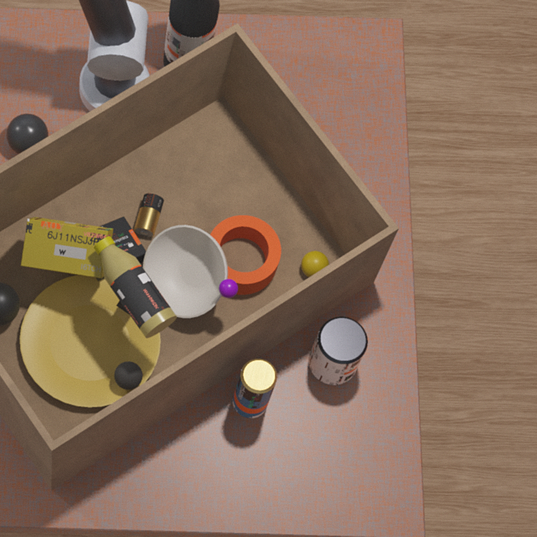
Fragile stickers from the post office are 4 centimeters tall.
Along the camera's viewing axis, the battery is 287 centimeters out.
